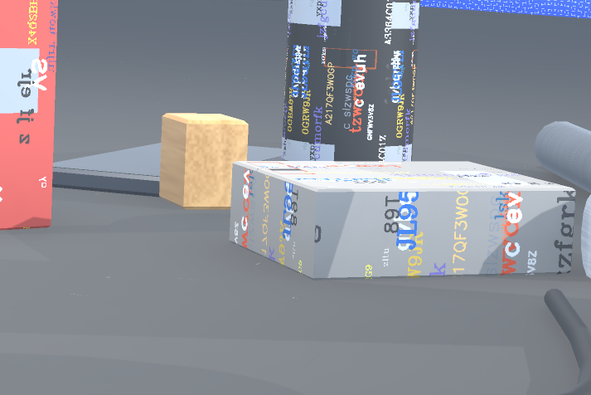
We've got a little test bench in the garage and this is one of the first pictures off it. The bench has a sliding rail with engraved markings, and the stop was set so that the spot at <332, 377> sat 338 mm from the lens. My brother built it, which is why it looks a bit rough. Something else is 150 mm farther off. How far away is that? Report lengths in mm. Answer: 488
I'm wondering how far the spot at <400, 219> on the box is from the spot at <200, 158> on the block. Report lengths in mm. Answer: 119
